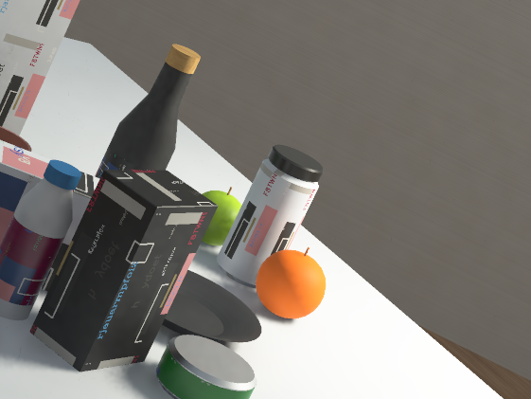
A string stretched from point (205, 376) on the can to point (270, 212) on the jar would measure 1.2 feet.
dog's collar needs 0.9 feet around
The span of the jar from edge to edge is 0.2 feet.
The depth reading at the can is 4.6 feet.
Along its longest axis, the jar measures 0.5 feet.
